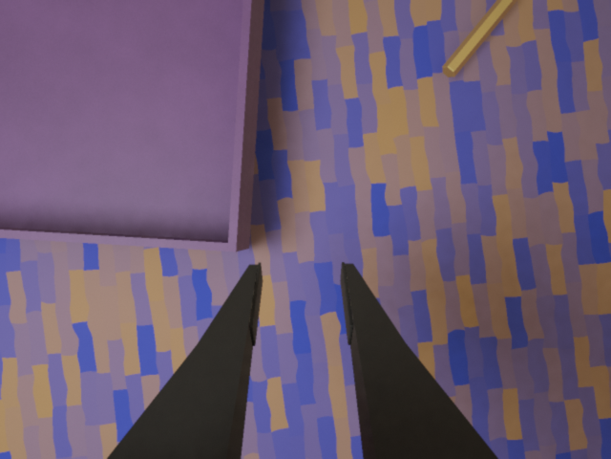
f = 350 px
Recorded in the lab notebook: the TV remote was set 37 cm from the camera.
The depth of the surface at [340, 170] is 18.8 cm.
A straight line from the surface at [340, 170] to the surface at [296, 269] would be 5.8 cm long.
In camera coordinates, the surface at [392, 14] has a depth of 18.9 cm.
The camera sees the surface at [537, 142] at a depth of 18.8 cm.
